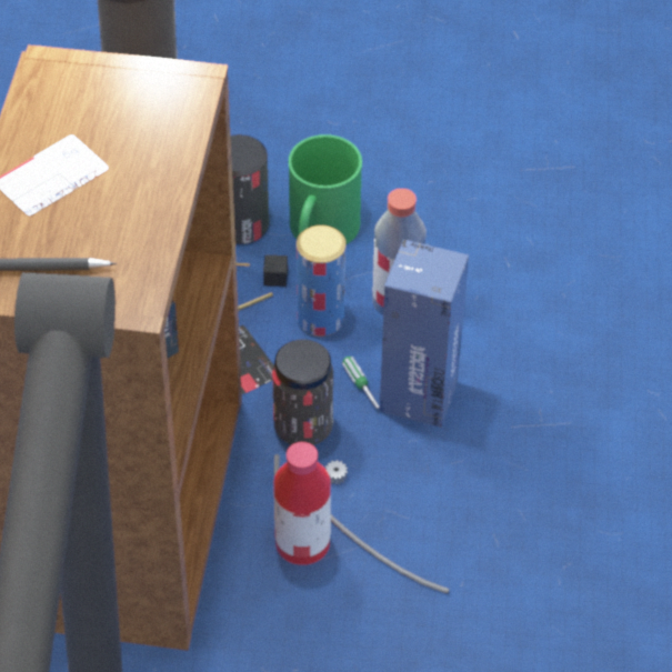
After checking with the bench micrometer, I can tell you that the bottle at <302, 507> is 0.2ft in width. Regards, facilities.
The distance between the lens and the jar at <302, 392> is 7.7ft.
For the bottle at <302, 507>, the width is 0.2ft.
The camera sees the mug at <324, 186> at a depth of 8.4ft.
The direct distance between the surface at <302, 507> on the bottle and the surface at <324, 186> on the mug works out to 1.6ft.
